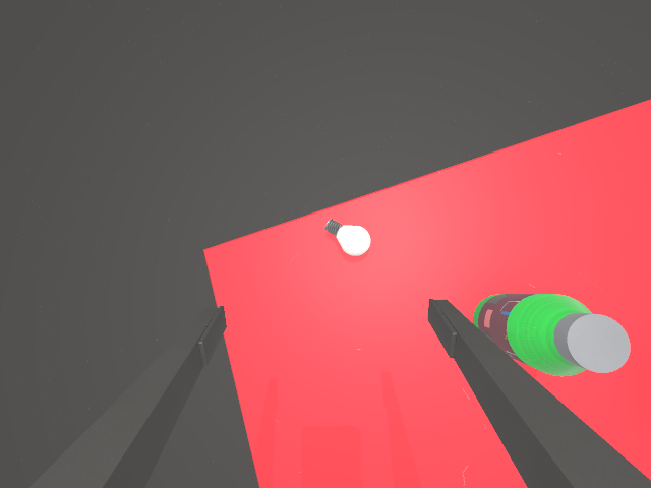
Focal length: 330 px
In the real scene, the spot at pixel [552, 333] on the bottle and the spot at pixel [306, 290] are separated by 20.2cm, point to point.
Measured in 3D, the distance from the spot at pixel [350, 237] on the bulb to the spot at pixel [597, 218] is 22.6cm.
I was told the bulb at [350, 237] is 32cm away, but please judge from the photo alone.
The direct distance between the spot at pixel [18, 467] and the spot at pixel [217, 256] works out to 168.5cm.
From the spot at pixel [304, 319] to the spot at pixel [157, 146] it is 140.4cm.
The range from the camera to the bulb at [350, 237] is 29.6cm.
